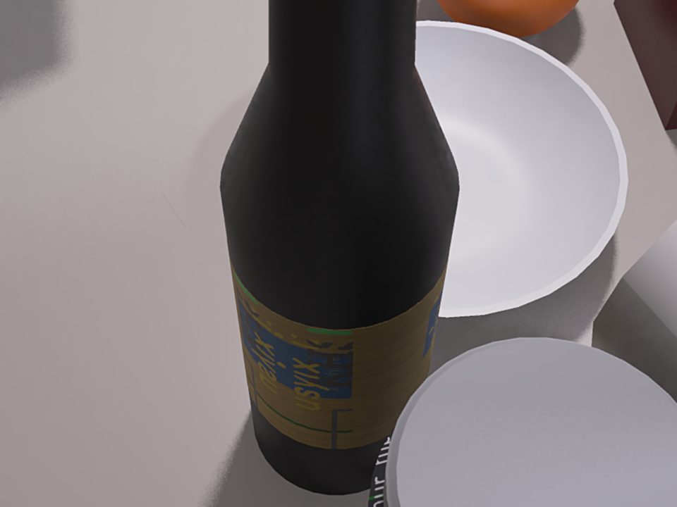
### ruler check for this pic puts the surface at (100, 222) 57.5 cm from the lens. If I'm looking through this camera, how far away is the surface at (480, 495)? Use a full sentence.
The surface at (480, 495) is at a depth of 27.1 cm.

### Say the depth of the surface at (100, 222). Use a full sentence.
Along the camera's viewing axis, the surface at (100, 222) is 57.5 cm out.

